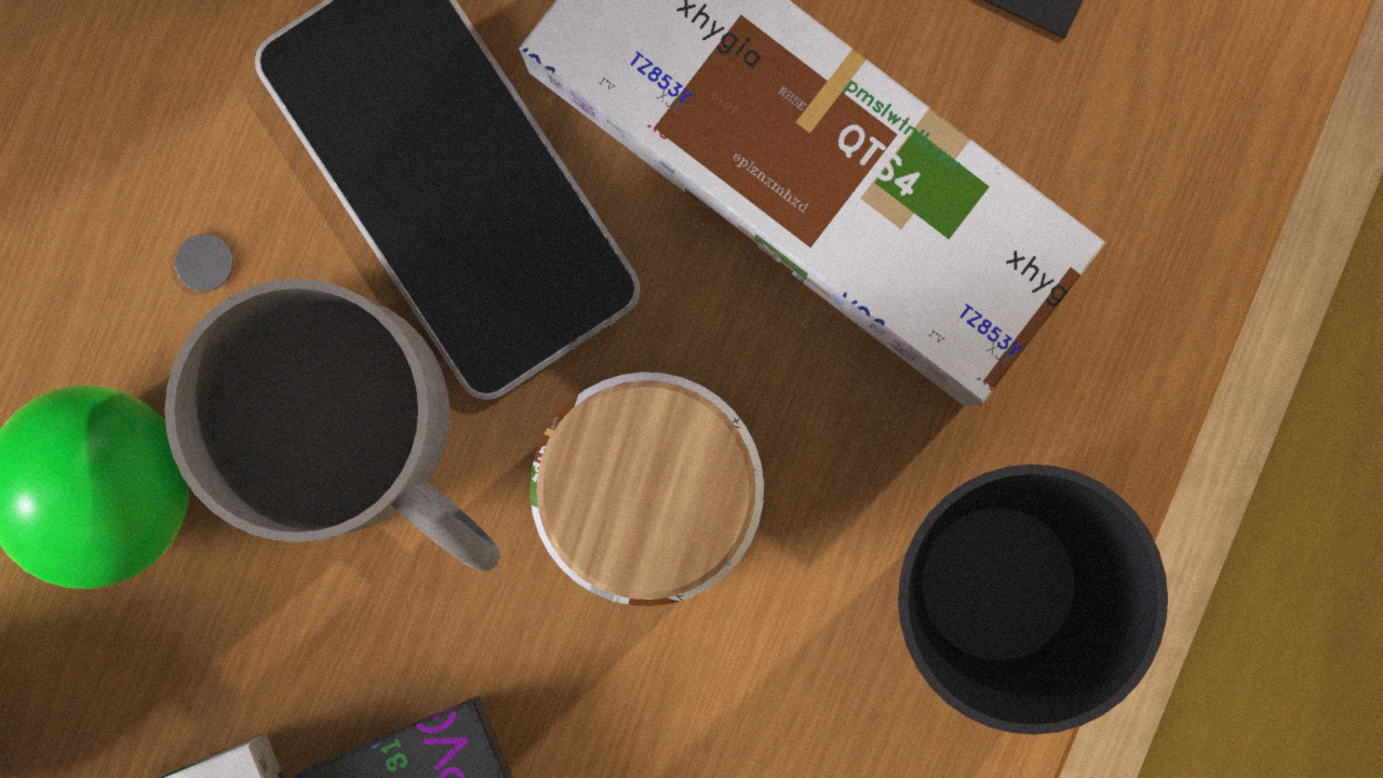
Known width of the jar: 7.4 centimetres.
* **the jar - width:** 7.4 centimetres
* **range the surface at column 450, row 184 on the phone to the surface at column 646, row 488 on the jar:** 20 centimetres
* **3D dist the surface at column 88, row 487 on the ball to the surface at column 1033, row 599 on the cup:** 34.4 centimetres
